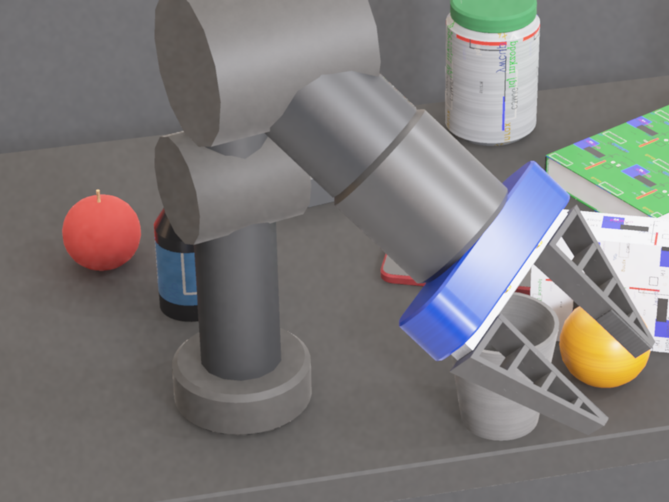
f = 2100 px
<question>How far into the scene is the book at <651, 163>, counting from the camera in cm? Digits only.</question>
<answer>172.4</answer>
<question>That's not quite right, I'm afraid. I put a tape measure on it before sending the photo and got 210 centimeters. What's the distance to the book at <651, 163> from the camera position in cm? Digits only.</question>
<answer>210</answer>
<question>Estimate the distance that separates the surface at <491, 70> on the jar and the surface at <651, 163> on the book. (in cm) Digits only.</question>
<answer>18.9</answer>
